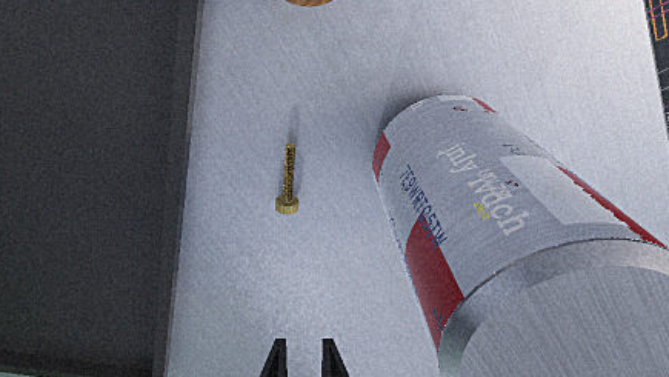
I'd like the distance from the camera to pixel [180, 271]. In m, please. 0.242 m.
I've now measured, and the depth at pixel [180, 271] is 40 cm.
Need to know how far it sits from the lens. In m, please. 0.4 m.
